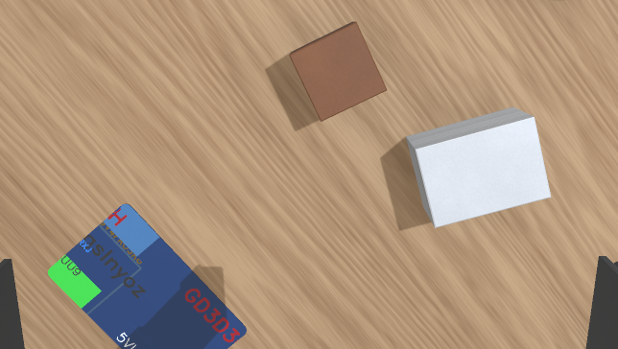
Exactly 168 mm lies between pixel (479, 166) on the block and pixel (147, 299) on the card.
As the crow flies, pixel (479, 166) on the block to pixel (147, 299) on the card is 168 mm.
